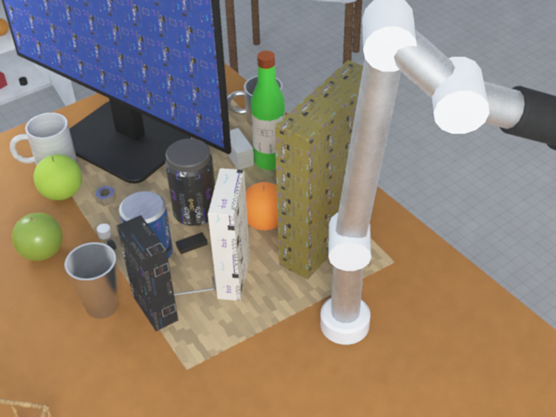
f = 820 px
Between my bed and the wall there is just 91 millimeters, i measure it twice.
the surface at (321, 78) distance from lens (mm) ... 2962
